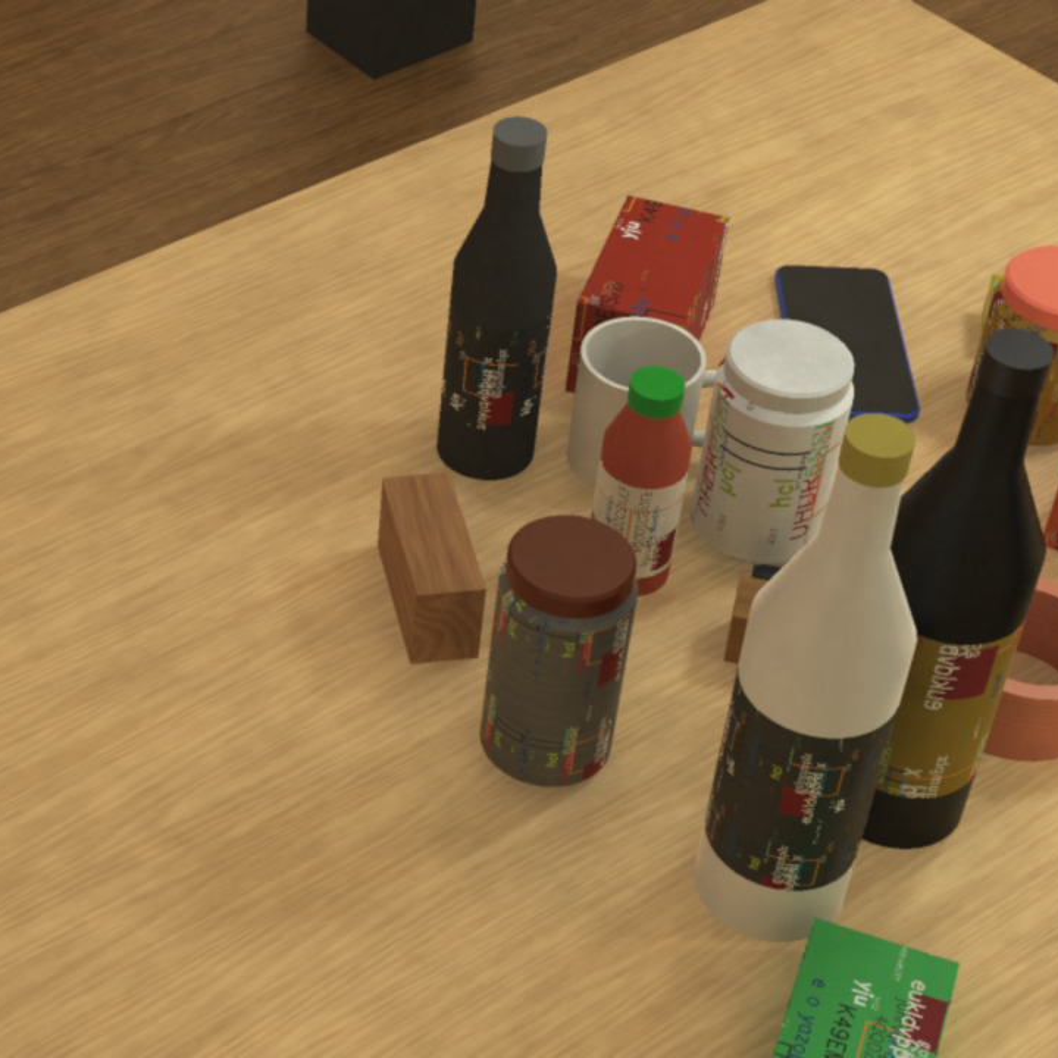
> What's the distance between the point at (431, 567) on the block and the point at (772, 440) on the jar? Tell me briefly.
Estimated: 8.1 inches.
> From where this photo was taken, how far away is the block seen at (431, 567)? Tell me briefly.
54 inches or so.
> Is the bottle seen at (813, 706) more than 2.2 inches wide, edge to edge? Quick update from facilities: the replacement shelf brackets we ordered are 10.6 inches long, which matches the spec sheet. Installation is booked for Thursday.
Yes
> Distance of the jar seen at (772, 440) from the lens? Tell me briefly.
Maybe 54.4 inches.
